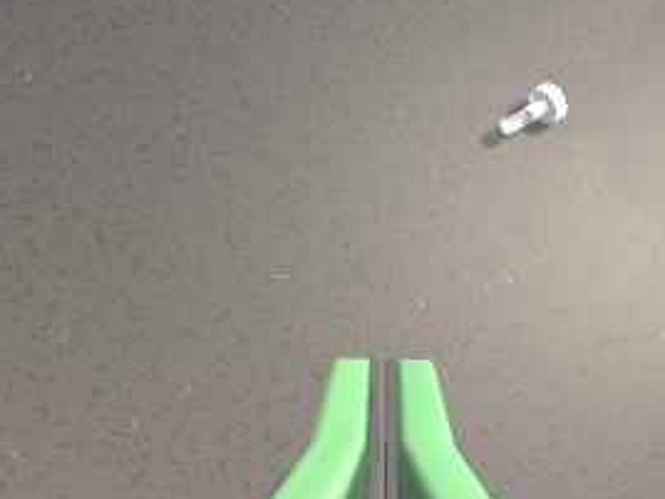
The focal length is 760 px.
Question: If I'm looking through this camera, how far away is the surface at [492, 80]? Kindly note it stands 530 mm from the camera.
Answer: It's 530 mm.

